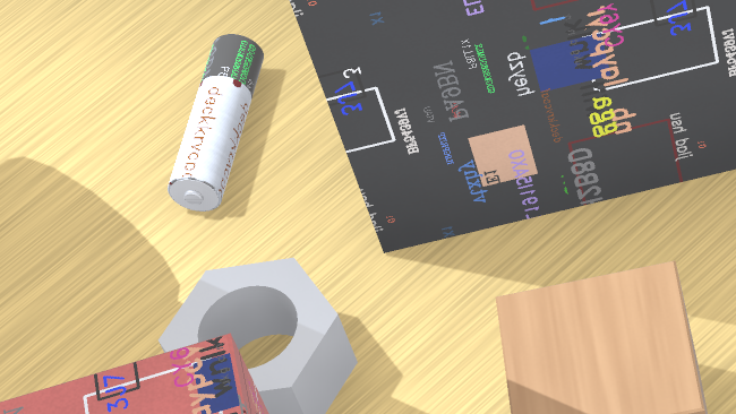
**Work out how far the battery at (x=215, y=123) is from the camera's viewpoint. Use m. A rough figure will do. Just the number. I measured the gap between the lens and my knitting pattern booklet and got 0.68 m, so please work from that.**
0.63

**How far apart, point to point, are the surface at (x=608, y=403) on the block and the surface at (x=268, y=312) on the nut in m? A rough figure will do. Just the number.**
0.11

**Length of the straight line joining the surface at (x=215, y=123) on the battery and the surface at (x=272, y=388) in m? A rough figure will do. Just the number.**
0.09

